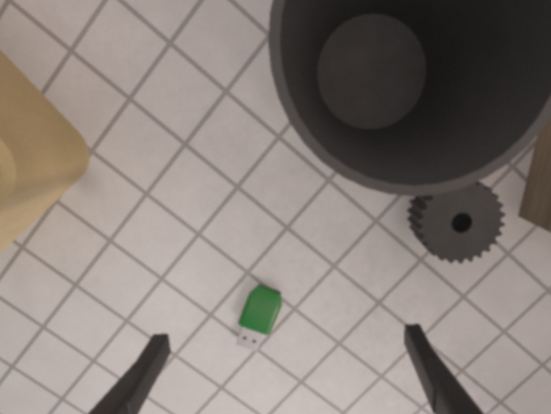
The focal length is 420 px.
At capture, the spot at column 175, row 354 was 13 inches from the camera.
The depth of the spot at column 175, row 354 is 13 inches.
